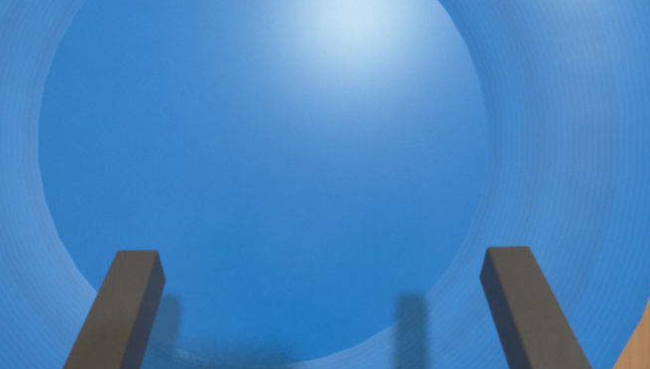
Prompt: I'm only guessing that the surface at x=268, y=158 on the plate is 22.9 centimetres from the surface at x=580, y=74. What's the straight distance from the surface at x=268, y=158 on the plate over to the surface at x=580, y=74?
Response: 10.7 centimetres.

